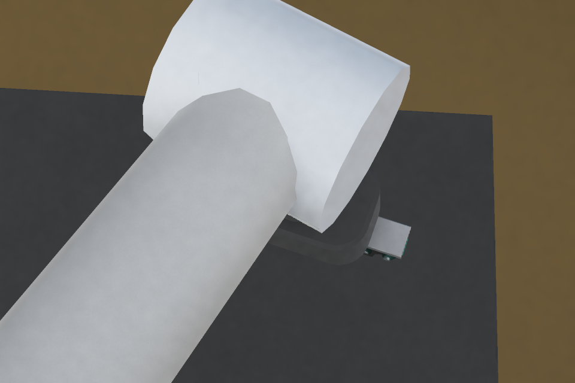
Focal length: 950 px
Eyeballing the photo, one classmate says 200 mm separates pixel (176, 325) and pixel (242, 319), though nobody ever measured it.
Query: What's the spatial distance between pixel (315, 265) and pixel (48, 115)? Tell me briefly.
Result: About 256 mm.
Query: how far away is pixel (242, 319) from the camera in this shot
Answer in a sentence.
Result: Its depth is about 723 mm.
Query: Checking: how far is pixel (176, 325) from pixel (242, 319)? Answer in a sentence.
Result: I'd say 380 mm.
